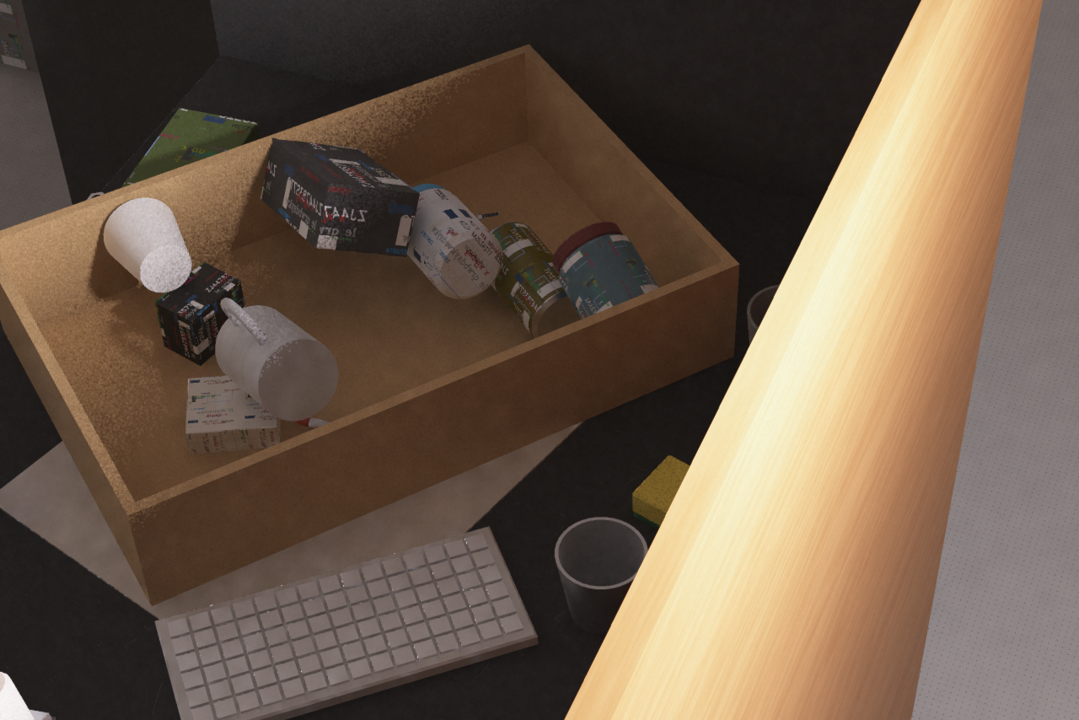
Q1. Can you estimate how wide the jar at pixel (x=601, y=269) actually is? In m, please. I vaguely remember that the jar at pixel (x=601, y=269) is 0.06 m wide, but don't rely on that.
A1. approximately 0.08 m

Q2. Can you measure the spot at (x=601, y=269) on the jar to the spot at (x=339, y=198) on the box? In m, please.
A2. approximately 0.25 m

